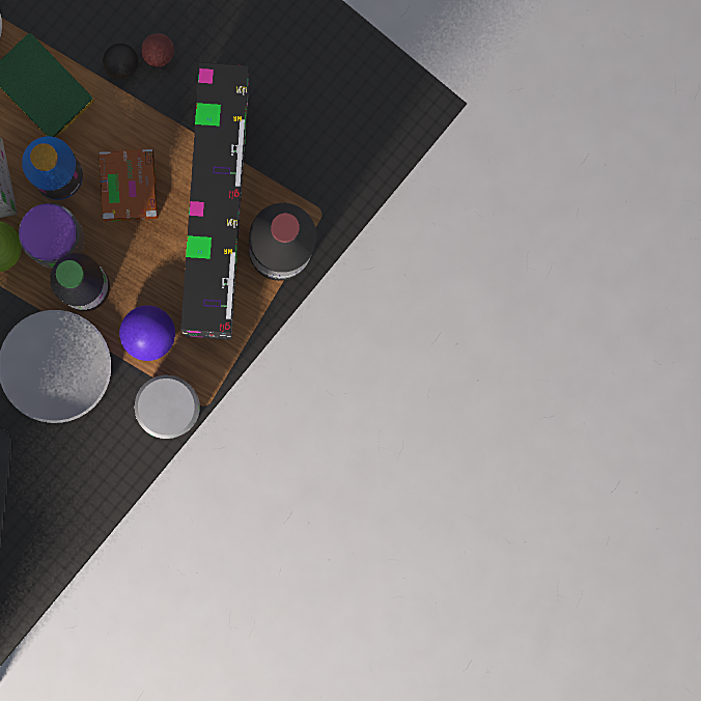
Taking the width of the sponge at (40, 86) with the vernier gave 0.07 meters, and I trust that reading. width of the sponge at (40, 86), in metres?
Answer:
0.07
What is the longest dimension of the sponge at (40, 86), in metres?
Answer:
0.11
